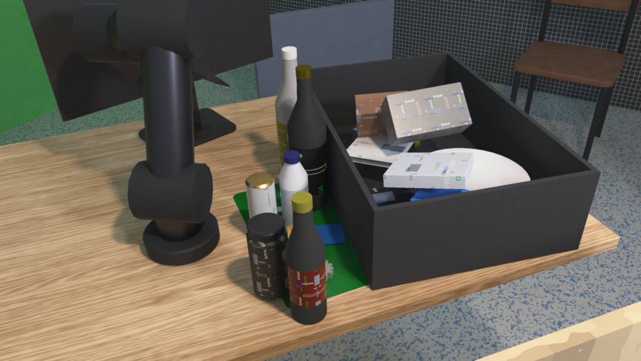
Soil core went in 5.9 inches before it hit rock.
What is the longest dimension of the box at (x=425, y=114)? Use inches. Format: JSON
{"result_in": 6.9}

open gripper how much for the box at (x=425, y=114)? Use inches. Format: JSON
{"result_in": 4.1}

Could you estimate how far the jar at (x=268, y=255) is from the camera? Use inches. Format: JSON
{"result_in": 34}

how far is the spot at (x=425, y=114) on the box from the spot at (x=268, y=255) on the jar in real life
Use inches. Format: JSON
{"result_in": 18.6}

